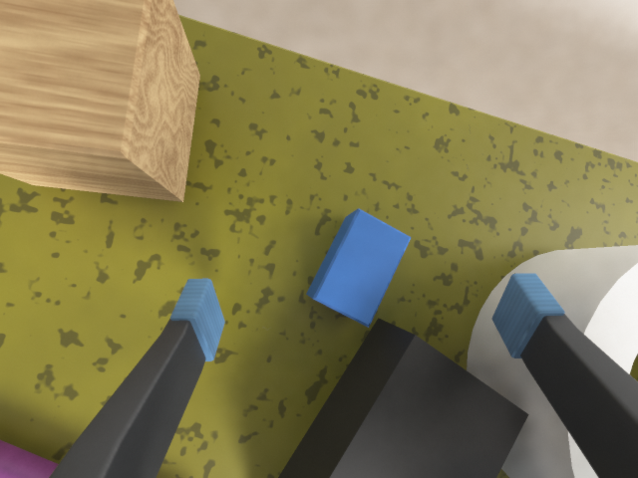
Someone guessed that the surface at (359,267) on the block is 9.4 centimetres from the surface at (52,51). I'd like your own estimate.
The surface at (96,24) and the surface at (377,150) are 10.3 centimetres apart.
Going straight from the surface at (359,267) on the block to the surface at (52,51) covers 10.1 centimetres.
